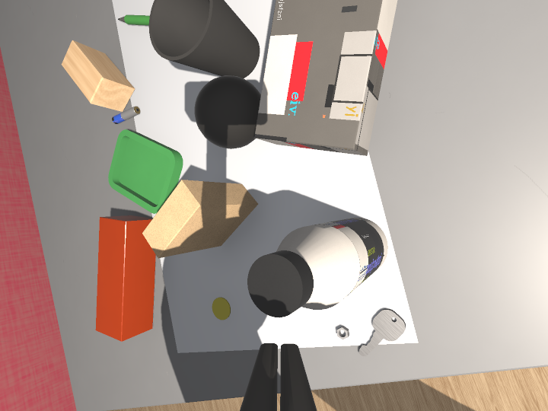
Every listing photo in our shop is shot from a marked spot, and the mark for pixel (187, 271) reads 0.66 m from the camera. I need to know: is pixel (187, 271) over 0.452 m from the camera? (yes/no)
Yes
